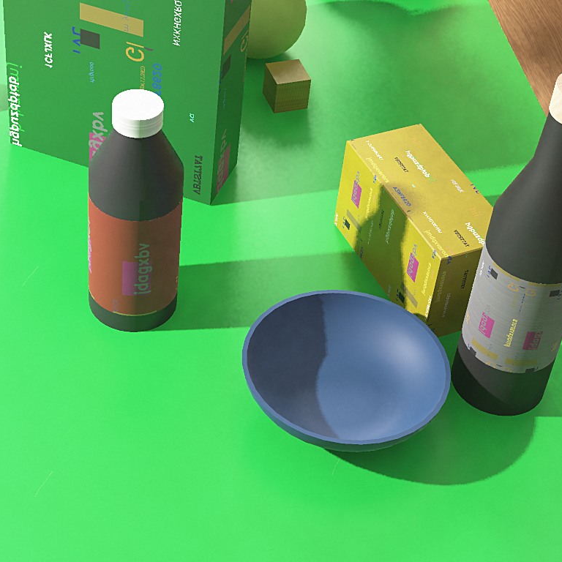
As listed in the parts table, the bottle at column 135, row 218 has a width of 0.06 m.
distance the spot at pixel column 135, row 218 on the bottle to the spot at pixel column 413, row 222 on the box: 0.19 m
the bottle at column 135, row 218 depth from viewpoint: 0.88 m
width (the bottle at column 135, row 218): 0.06 m
